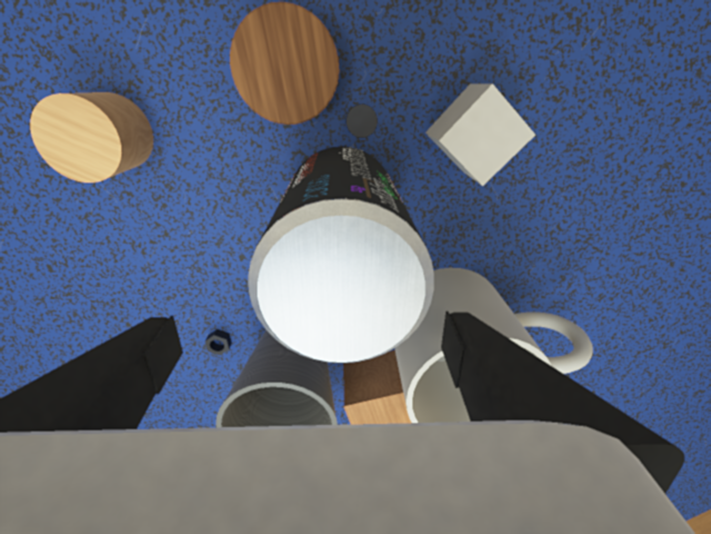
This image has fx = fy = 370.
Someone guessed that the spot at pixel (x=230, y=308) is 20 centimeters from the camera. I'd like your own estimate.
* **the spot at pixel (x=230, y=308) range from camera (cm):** 27
